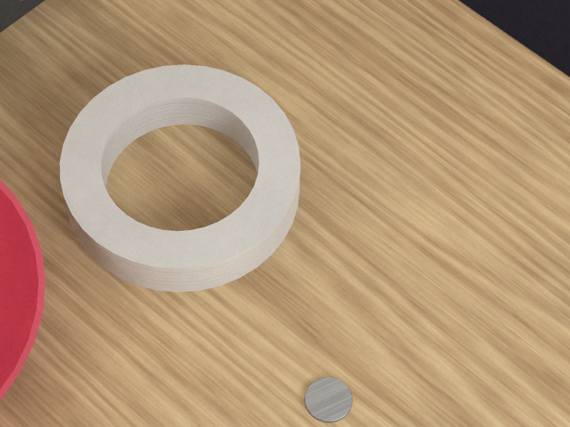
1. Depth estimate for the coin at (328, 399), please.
Roughly 68.1 centimetres from the viewpoint.
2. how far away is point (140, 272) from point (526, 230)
18.8 centimetres or so.
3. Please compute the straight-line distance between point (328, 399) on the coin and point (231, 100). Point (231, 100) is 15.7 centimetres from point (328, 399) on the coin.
From what you told me, 15.7 centimetres.
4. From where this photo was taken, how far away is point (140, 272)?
69.3 centimetres.
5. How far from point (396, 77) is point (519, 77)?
It comes to 6.3 centimetres.
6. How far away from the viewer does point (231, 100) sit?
Depth: 73.1 centimetres.
